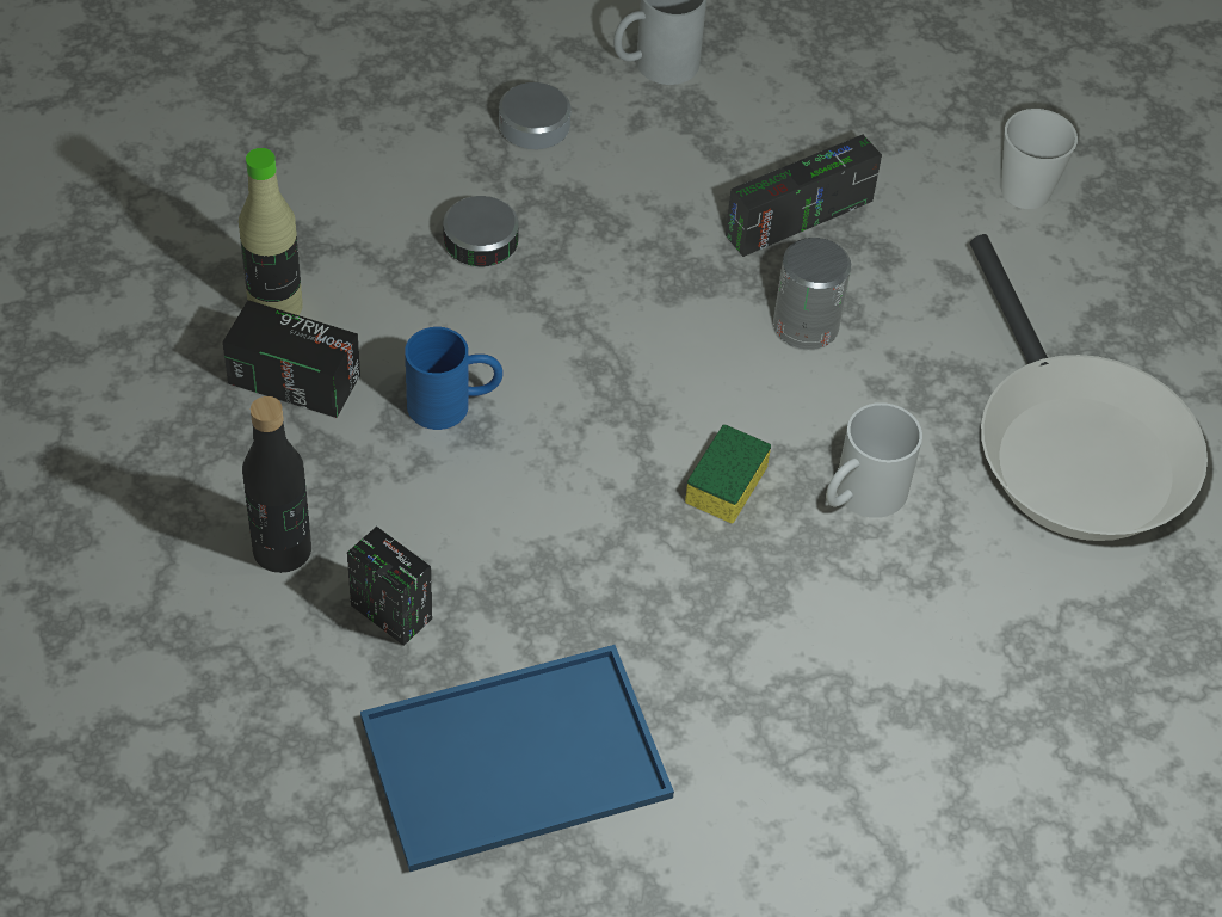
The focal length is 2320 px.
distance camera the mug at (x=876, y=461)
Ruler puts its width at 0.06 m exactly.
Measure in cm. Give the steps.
True span = 6.0 cm, as given
Endpoints: (842, 448), (913, 471)
Apparent span = sqrt((913 - 842)^2 + (471 - 448)^2) = 75 px
Distance from the camera = focal length * true span / apparent span = 2320 * 6.0 / 75 = 185.6 cm
